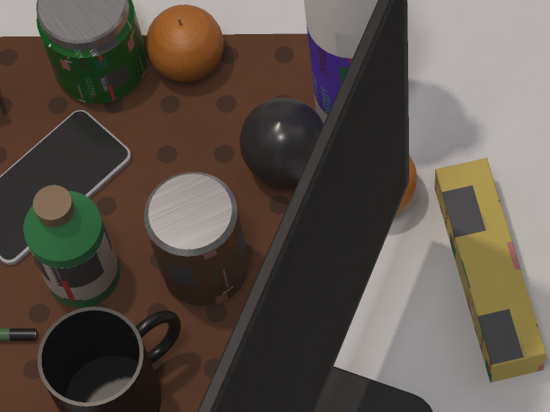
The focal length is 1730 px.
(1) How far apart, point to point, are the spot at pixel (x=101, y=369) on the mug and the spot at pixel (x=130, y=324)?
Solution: 10.5 cm
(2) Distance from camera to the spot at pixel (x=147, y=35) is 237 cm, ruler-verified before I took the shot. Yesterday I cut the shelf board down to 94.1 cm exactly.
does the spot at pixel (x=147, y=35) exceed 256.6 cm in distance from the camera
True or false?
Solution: false
